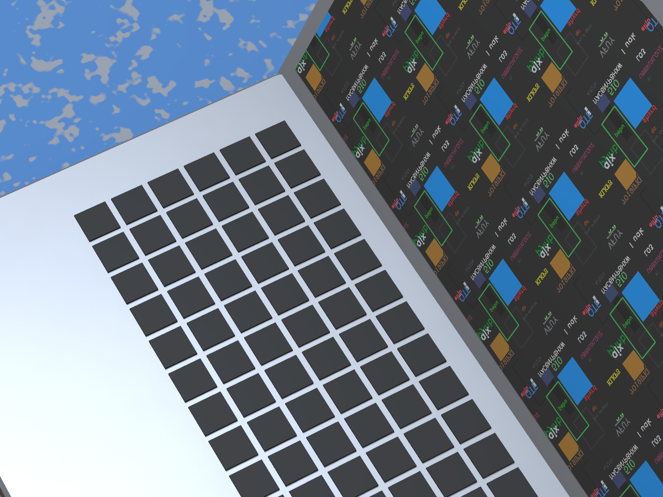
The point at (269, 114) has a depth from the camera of 1.035 m.
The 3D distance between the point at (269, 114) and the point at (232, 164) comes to 0.034 m.
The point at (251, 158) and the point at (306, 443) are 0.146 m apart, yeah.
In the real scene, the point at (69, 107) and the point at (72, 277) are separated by 0.102 m, point to point.
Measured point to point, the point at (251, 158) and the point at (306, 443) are 0.146 m apart.
